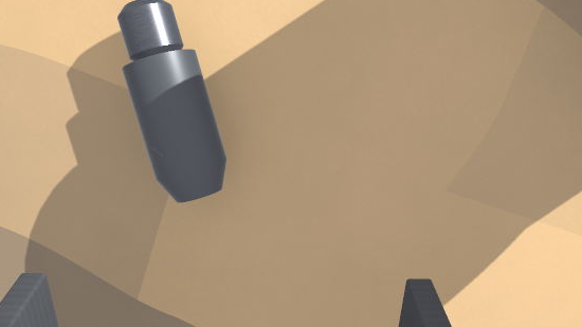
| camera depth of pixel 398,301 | 0.132 m. |
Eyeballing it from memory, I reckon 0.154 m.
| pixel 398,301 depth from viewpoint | 0.132 m. |
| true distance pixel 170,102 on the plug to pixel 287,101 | 0.032 m. |
